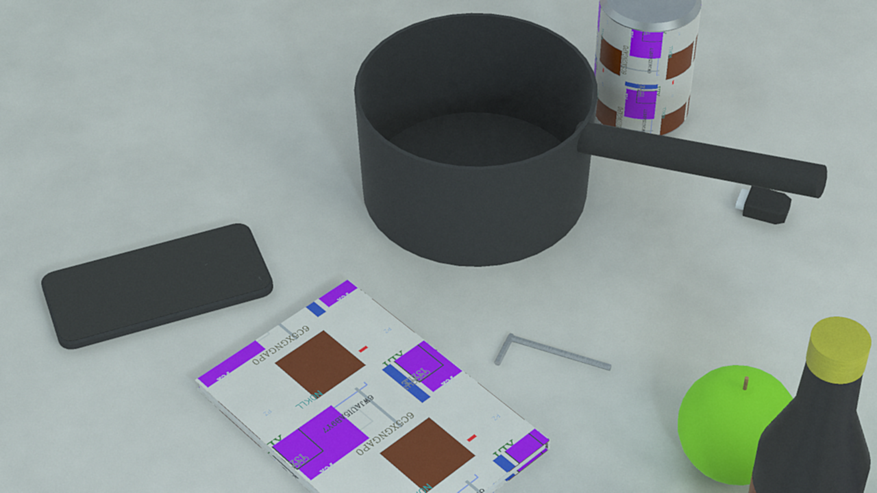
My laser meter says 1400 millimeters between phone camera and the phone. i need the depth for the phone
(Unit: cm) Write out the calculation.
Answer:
Distance from the camera ≈ 140.0 cm (as stated)
There's nothing to calculate: the depth is 140.0 cm.
